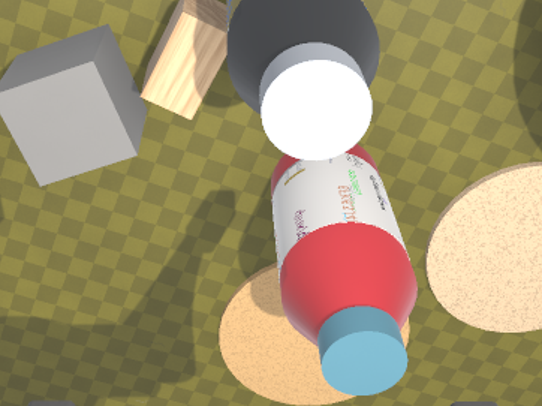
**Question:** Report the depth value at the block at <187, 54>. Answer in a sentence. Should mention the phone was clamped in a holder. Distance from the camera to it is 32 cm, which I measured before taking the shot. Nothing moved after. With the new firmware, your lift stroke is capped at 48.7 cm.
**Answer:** The block at <187, 54> is at a depth of 32 cm.

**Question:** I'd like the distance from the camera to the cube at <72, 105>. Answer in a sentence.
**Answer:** The scene depth at the cube at <72, 105> is 32 cm.

